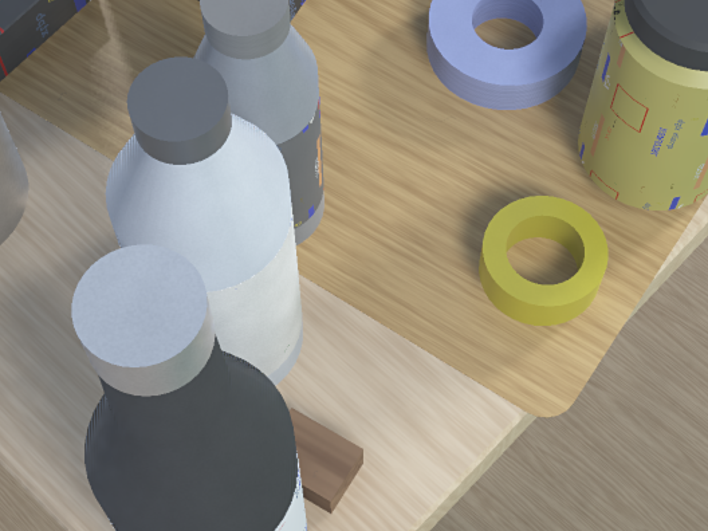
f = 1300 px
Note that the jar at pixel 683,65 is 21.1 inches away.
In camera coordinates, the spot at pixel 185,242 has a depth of 18.4 inches.
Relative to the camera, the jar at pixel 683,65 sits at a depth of 21.1 inches.
